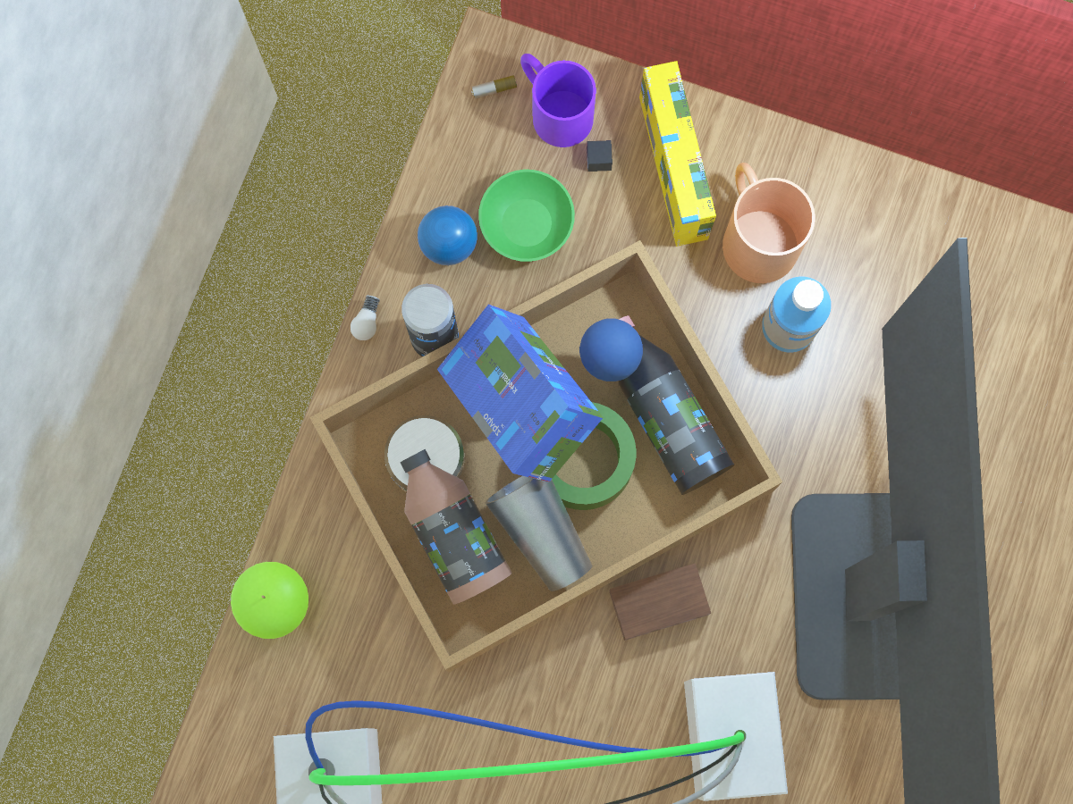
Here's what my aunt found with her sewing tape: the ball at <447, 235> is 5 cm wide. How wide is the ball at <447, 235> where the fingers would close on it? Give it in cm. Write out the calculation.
True size ≈ 5.0 cm (as stated)
There's nothing to calculate: the width is 5.0 cm.
